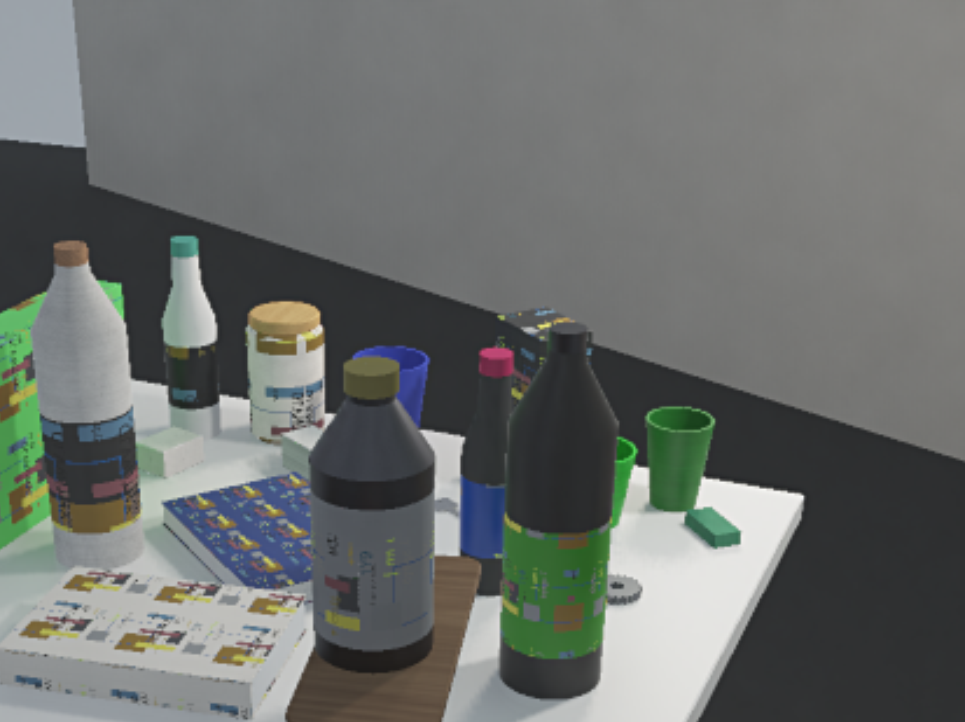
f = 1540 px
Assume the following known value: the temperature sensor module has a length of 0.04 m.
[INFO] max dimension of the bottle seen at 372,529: 0.175 m
